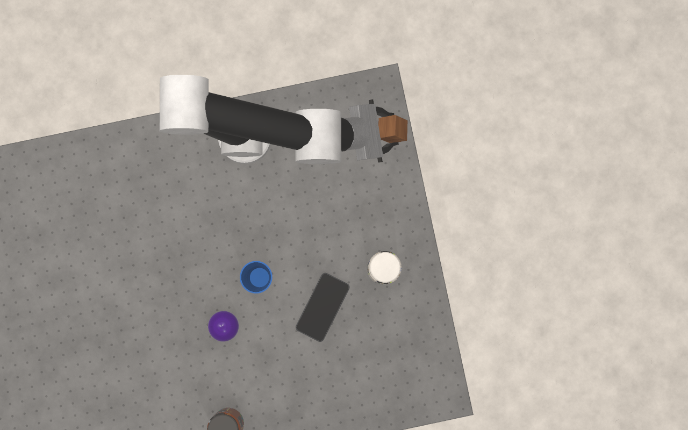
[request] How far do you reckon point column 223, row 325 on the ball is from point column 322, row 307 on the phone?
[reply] Approx. 0.22 m
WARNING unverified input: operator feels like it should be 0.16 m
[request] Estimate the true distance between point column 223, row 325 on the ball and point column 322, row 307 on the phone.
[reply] Approx. 0.22 m
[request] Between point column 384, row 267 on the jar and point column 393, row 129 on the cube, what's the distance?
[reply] Approx. 0.29 m
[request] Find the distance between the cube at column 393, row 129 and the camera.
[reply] Approx. 2.38 m
